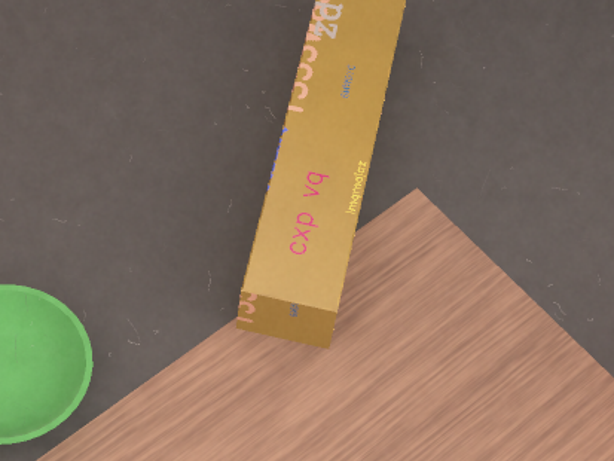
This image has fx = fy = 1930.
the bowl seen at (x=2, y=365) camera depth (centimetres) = 88.5
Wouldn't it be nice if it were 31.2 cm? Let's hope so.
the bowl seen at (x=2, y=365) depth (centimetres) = 88.5
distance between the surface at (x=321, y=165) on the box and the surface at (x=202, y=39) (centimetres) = 12.2
